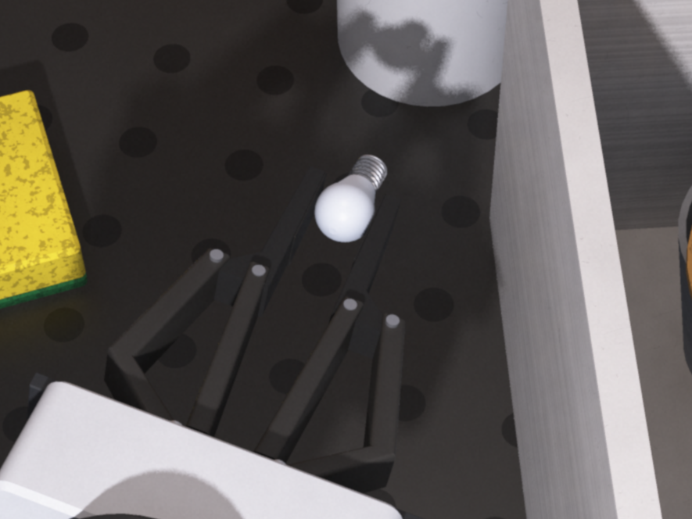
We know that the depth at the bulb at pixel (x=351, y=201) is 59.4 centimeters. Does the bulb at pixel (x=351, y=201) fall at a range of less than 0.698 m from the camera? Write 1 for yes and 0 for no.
1

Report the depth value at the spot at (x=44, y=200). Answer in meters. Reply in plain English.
It's 0.729 m away.

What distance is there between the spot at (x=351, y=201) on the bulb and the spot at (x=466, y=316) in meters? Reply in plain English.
0.145 m

